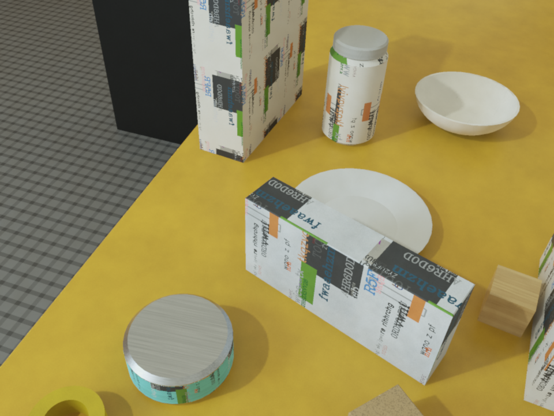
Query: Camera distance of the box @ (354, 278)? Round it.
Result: Approximately 42 cm
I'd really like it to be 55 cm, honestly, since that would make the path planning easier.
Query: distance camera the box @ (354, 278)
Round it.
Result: Approximately 42 cm
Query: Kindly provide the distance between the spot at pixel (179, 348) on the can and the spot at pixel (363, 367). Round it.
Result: Approximately 15 cm
